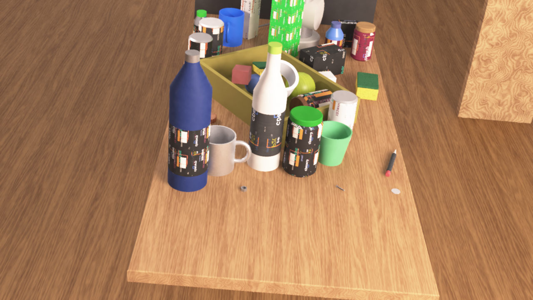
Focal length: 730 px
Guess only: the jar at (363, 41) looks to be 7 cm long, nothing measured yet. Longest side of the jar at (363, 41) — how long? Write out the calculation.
Depth ≈ 222.8 cm
Endpoints: (359, 61), (366, 22)
Apparent span = √((366 − 359)² + (61 − 22)²) = 40 px
Physical span = depth × apparent span / focal length = 222.8 × 40 / 730 = 12.2 cm
